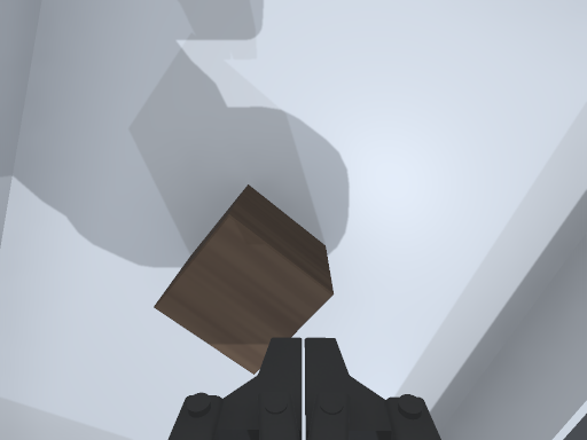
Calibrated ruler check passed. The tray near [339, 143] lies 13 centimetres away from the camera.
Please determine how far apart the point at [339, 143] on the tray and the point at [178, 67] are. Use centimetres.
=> around 6.3 centimetres
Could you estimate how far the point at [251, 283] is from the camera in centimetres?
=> around 10.5 centimetres
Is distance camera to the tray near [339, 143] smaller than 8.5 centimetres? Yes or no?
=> no
